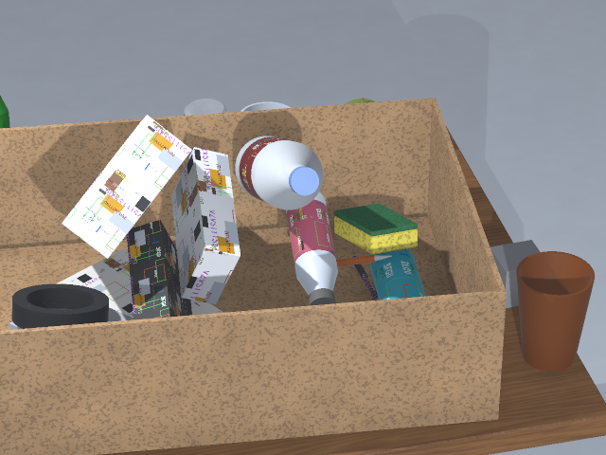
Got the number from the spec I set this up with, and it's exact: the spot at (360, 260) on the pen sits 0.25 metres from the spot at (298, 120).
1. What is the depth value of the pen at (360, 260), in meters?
3.2
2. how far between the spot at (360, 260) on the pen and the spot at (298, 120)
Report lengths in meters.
0.25
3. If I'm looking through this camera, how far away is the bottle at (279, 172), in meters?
2.98
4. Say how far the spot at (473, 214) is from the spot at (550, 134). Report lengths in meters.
2.69
